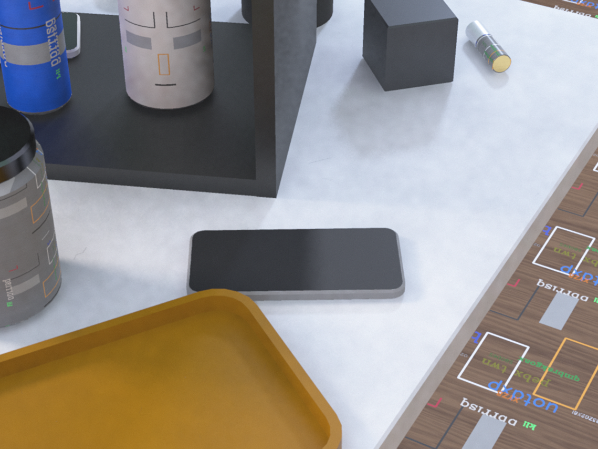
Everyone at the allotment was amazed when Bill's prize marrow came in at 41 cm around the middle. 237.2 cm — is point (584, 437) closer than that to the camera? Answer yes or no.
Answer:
yes
